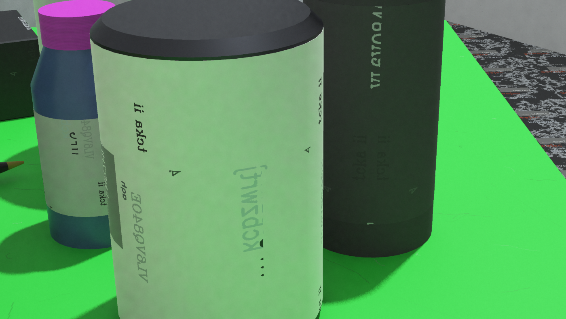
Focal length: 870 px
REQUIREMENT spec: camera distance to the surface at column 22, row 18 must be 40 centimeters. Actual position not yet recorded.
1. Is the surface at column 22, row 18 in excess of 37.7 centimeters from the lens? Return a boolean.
True
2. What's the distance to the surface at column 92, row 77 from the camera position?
33.9 centimeters
